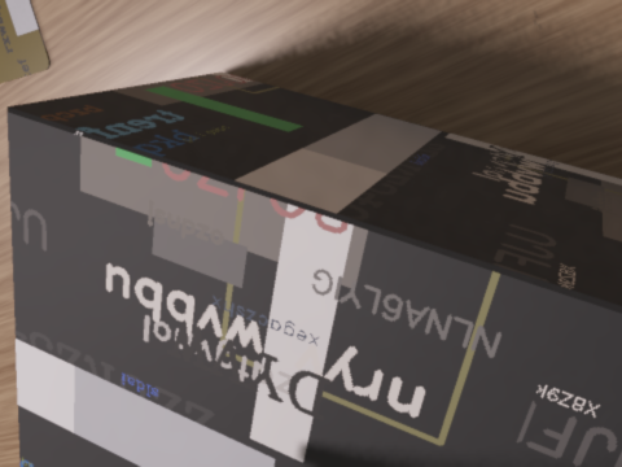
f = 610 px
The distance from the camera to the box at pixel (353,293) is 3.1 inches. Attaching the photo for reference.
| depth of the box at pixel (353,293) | 3.1 inches. |
